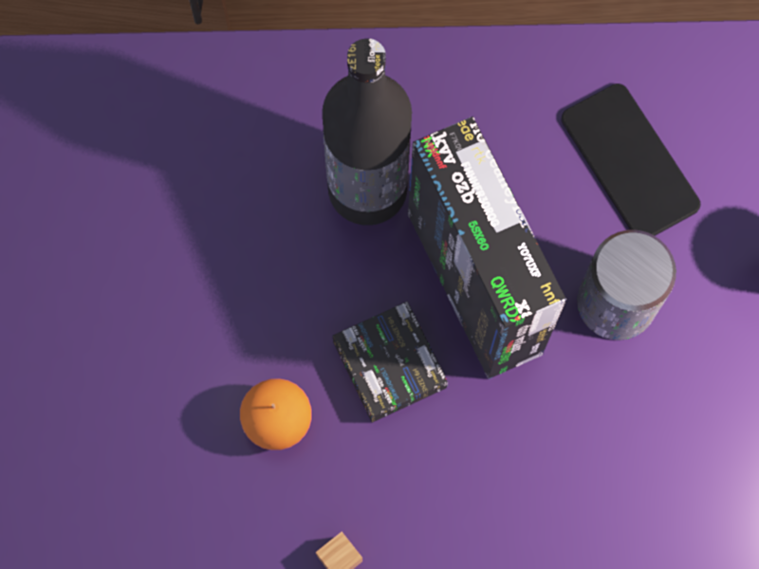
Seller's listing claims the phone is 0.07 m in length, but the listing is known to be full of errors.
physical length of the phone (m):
0.15
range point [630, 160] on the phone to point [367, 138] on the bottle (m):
0.32
